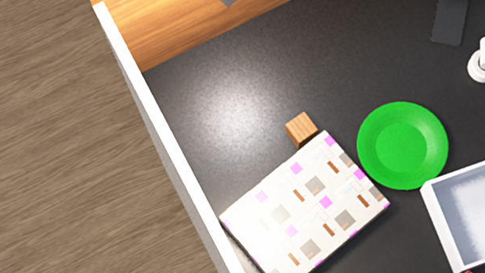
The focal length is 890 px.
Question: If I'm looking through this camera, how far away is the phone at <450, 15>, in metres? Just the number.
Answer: 2.03

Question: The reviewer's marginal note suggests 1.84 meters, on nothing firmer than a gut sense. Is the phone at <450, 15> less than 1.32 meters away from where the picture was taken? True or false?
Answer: False

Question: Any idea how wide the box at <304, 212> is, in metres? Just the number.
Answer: 0.21

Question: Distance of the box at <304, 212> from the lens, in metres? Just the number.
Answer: 1.88

